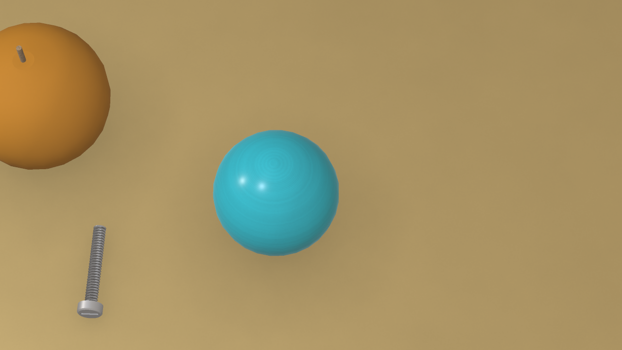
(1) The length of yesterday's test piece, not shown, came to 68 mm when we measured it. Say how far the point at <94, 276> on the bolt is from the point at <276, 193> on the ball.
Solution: ~97 mm
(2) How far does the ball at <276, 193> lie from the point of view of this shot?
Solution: ~619 mm
